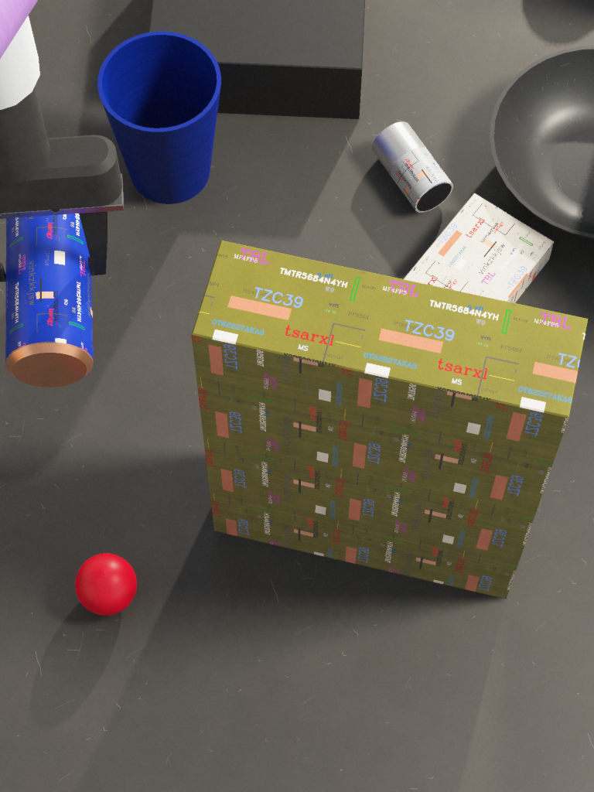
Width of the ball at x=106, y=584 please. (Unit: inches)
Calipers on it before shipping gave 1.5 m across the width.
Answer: It looks closer to 1.5 inches, so I'd double-check that 1.5 m.
